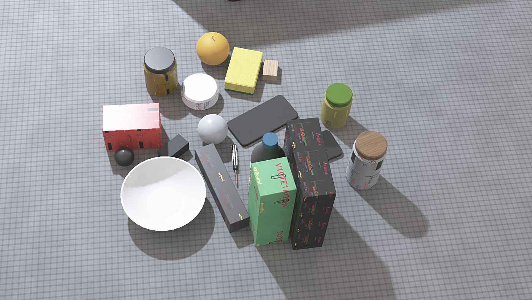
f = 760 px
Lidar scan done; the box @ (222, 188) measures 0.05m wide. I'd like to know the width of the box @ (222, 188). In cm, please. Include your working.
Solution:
Actual size ≈ 5.0 cm, as given
So the width is 5.0 cm.
